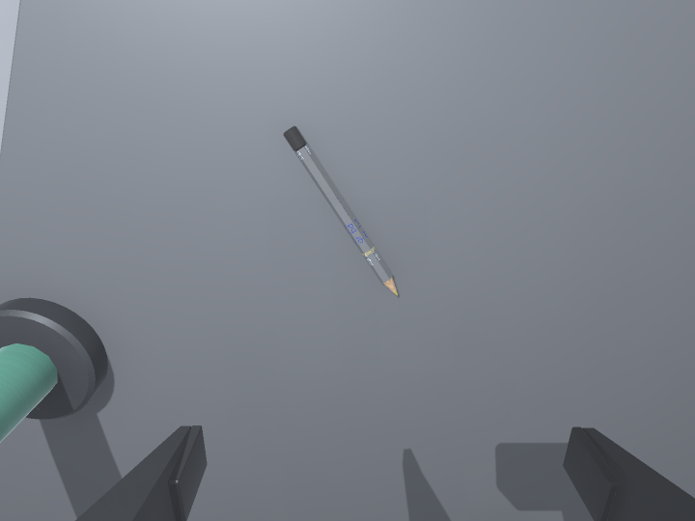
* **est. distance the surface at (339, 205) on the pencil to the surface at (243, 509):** 28 centimeters
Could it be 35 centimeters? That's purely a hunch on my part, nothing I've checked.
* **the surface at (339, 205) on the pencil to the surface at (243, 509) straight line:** 28 centimeters
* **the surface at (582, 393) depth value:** 33 centimeters
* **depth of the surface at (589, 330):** 31 centimeters
